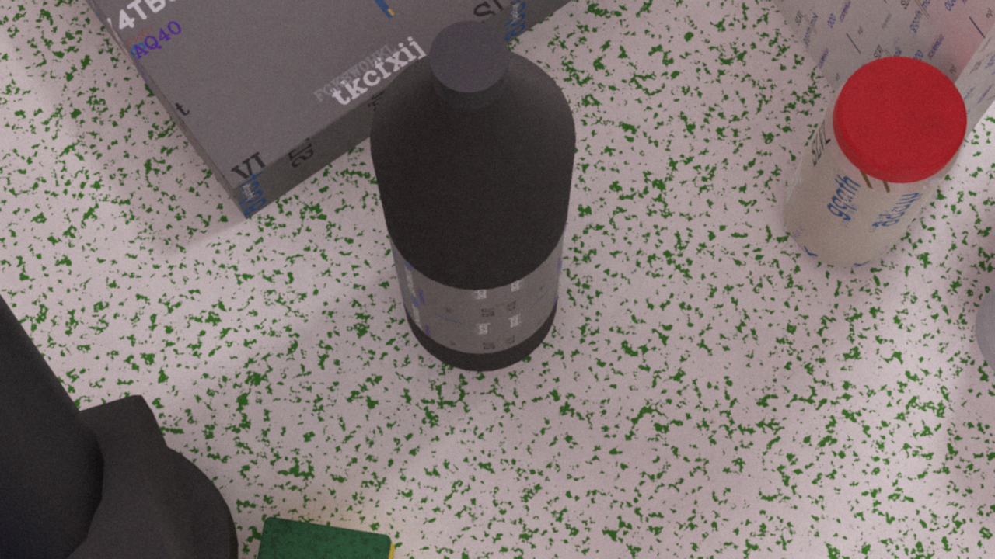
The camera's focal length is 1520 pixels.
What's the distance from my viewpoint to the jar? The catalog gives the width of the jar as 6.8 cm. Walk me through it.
Physical size = 6.8 cm (as stated)
Edge pixels: (819, 121), (926, 201)
Apparent size = sqrt((926 - 819)^2 + (201 - 121)^2) = 134 px
Depth = focal length * physical size / apparent size = 1520 * 6.8 / 134 = 77.1 cm
